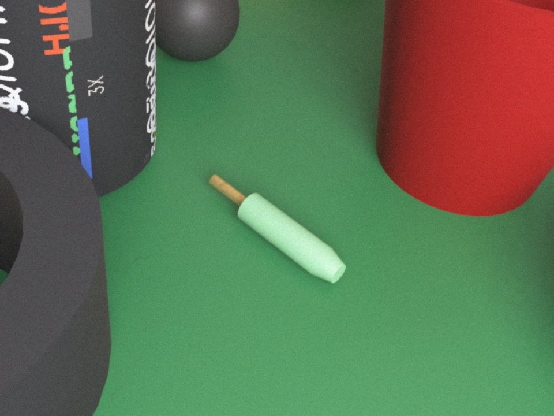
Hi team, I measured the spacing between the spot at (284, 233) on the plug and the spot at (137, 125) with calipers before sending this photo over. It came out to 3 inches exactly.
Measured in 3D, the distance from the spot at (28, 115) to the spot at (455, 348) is 7 inches.
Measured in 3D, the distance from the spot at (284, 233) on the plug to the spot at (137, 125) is 3 inches.
